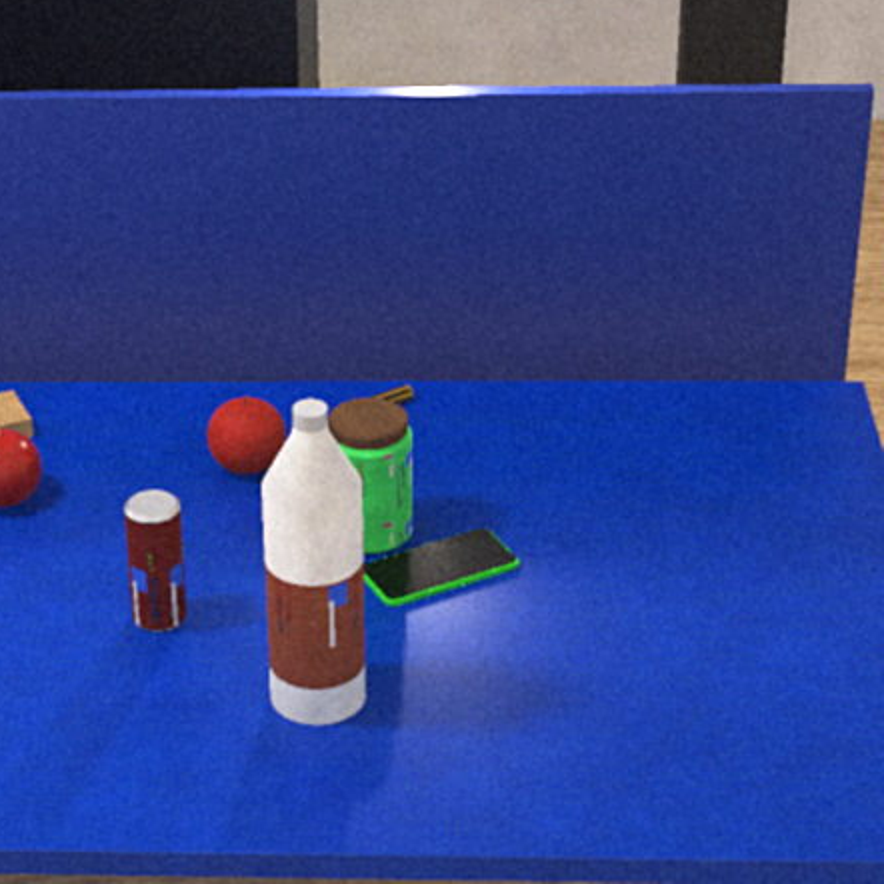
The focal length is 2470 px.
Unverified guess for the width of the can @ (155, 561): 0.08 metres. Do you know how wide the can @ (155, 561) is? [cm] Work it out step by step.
Depth ≈ 234.3 cm
Edges: (129, 562), (183, 559)
Span in pixels = sqrt((183 - 129)^2 + (562 - 559)^2) = 54 px
Real span = depth * span in pixels / focal length = 234.3 * 54 / 2470 = 5.1 cm
